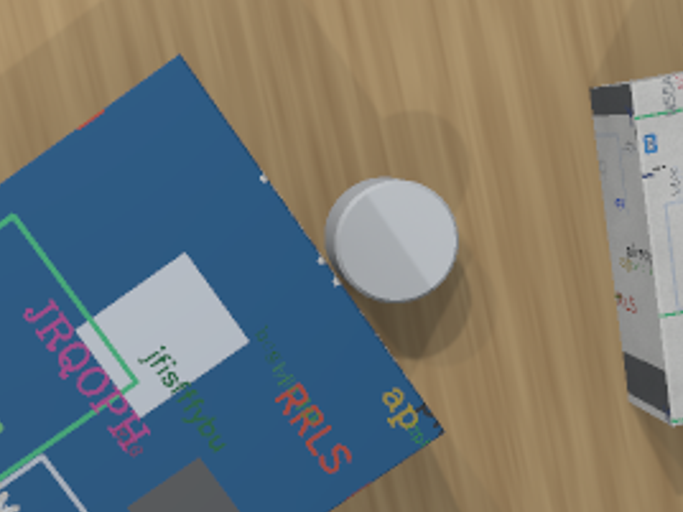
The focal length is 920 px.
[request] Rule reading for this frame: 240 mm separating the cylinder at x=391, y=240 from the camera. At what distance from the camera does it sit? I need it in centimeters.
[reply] 24 cm
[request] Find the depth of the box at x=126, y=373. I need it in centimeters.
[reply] 21.1 cm
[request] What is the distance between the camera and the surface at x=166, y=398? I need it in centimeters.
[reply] 21.4 cm
